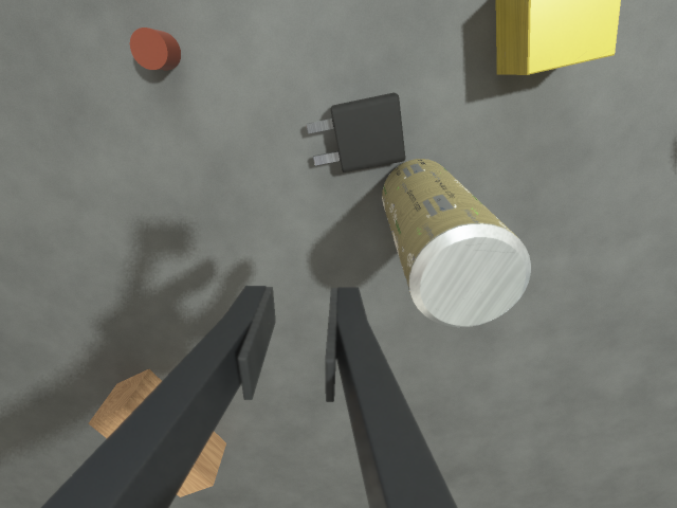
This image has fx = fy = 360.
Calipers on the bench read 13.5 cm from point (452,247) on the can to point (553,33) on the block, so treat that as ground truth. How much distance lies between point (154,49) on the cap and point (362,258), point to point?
19.8 cm.
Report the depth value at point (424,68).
23.3 cm.
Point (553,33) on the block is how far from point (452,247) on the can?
13.5 cm.
